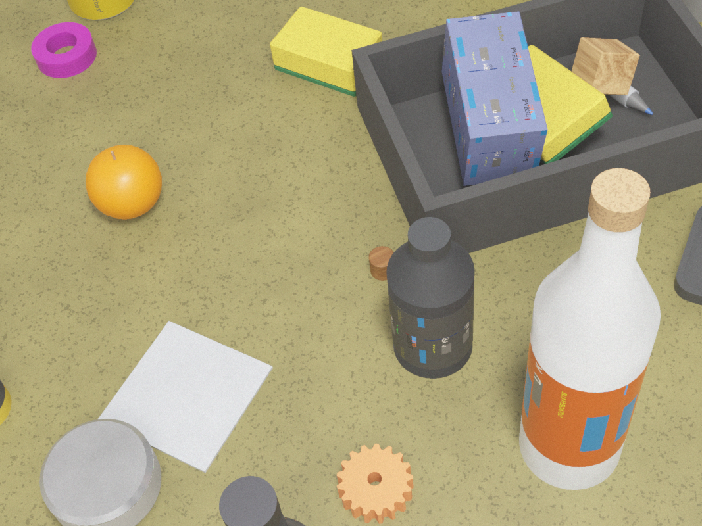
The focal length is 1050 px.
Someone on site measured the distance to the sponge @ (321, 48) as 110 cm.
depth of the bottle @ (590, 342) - 66.6 cm.
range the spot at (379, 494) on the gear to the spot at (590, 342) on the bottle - 24.7 cm.
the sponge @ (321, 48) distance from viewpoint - 110 cm.
